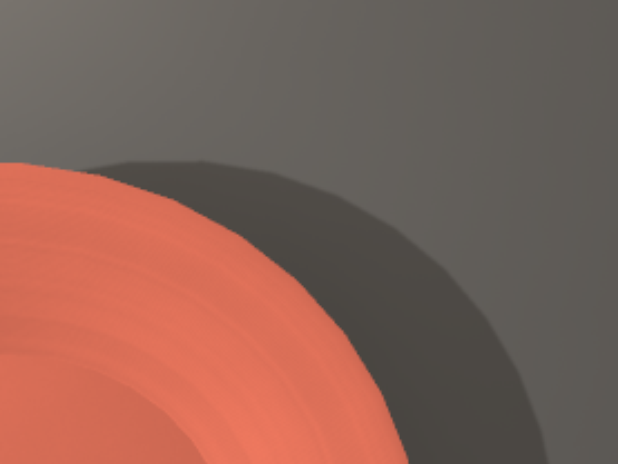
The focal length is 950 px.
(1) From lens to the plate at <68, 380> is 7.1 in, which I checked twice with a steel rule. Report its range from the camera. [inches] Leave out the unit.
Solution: 7.1
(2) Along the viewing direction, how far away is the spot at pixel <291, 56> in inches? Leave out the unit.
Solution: 7.8
